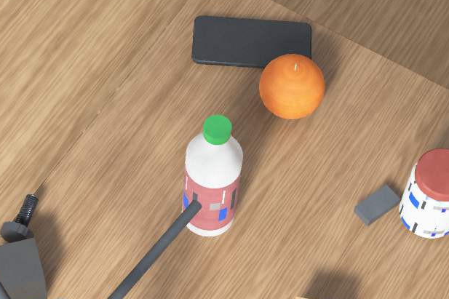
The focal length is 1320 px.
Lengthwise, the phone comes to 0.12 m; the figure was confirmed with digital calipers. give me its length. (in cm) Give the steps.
Physical size = 12.0 cm, as given
No estimate is needed, so the answer is 12.0 cm.
